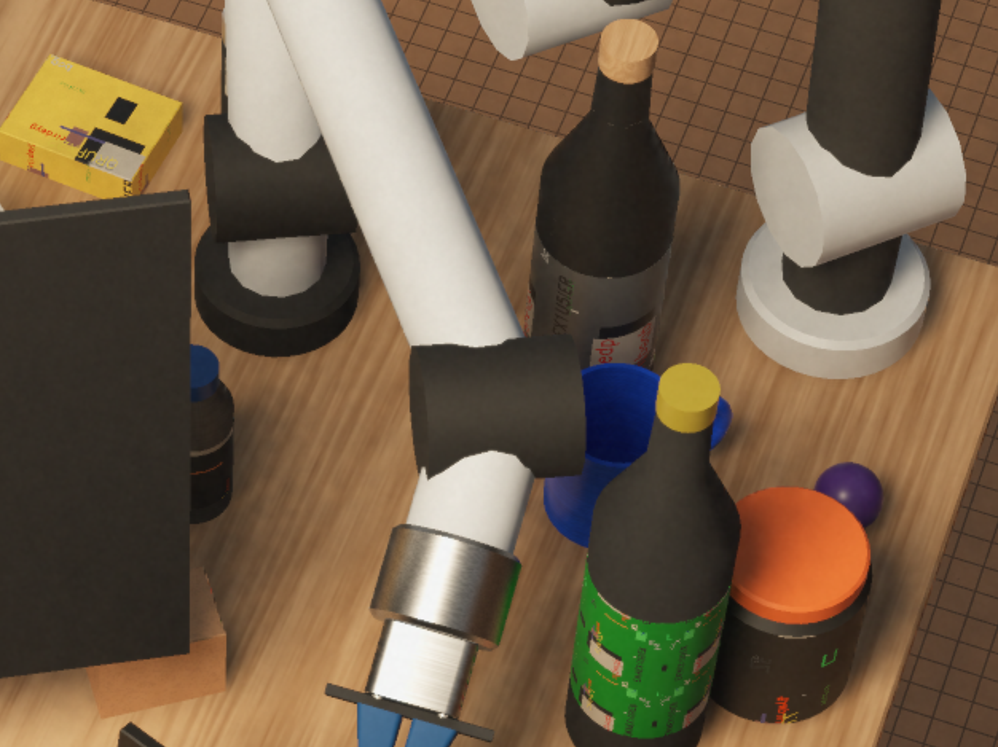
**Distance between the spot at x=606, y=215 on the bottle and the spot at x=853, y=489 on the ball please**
around 0.23 metres

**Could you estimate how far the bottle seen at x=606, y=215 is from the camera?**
around 2.2 metres

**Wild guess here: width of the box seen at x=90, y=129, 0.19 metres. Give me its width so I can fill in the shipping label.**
around 0.09 metres

